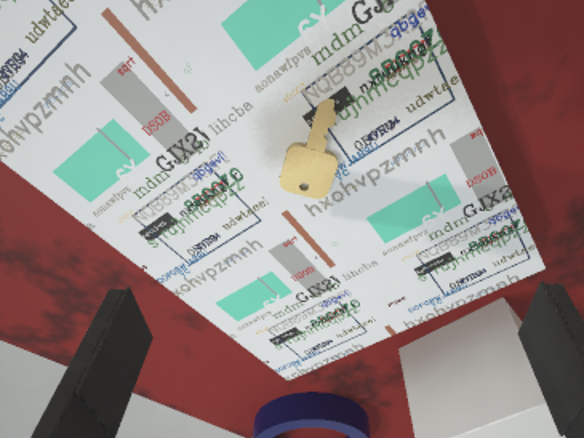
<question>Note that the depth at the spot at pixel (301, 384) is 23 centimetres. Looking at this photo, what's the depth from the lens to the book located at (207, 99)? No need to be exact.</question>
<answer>12 centimetres.</answer>
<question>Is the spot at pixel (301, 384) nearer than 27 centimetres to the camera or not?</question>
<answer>Yes.</answer>
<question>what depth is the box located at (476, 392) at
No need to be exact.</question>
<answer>16 centimetres.</answer>
